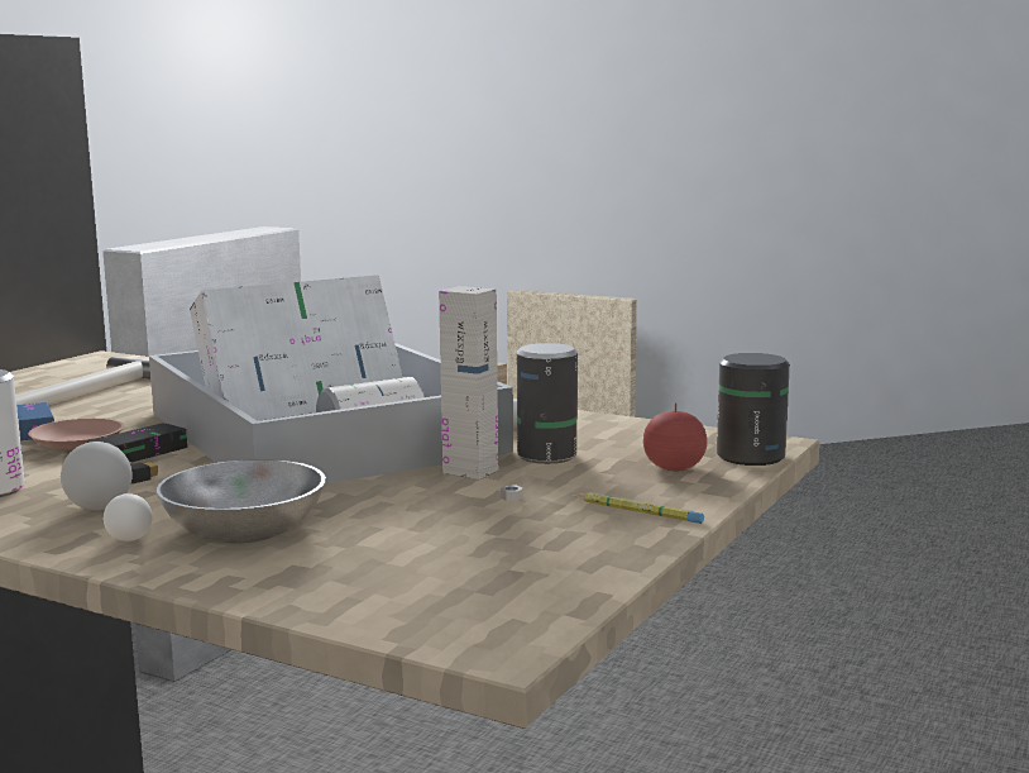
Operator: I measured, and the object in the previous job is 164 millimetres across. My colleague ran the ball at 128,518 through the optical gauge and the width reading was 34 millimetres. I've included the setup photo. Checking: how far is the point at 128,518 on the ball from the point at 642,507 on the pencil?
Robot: about 389 millimetres
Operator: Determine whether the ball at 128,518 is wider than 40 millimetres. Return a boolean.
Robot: false
